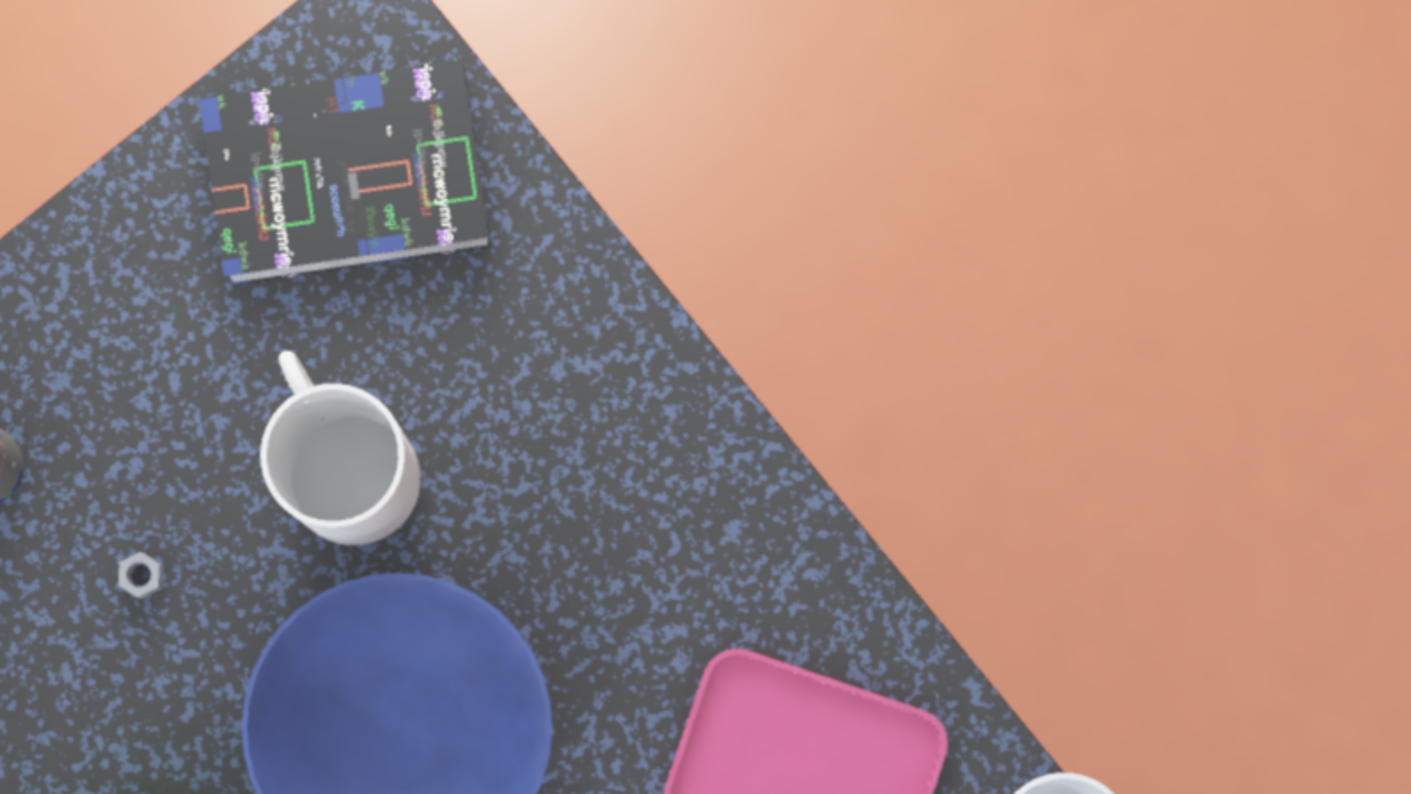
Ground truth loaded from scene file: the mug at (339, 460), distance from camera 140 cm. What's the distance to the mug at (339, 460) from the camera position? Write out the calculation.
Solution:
Distance from the camera = 140.0 cm (from the question)
Answer: 140.0 cm
